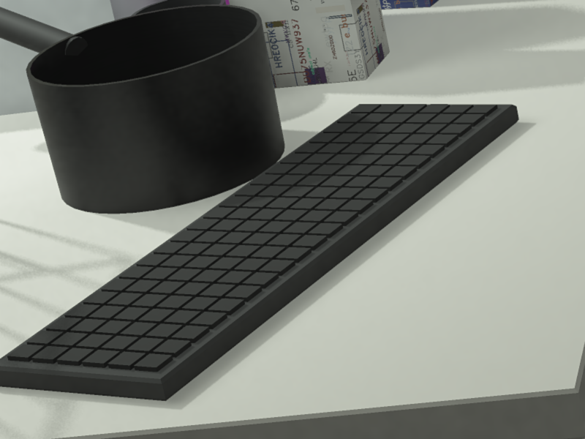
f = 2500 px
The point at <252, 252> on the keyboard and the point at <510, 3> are 1.8 feet apart.
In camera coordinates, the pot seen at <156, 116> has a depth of 5.6 feet.
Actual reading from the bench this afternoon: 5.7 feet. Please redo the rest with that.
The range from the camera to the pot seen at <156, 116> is 5.7 feet.
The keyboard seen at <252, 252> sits 5.2 feet from the camera.
